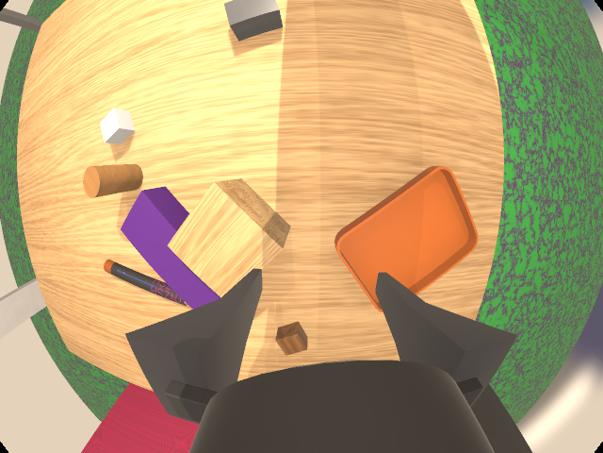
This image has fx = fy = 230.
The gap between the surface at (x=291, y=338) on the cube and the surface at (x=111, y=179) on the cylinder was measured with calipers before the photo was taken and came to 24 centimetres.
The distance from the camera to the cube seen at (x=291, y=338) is 22 centimetres.
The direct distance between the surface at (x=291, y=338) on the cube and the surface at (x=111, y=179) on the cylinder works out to 24 centimetres.
